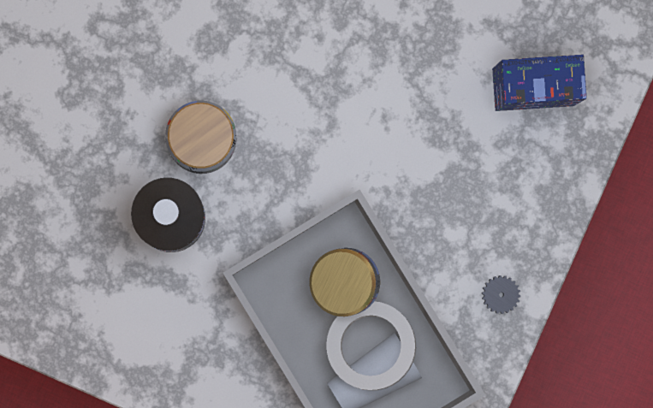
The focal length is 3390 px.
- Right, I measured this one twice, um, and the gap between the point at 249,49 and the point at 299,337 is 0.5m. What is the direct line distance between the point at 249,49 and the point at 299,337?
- I get 0.5m.
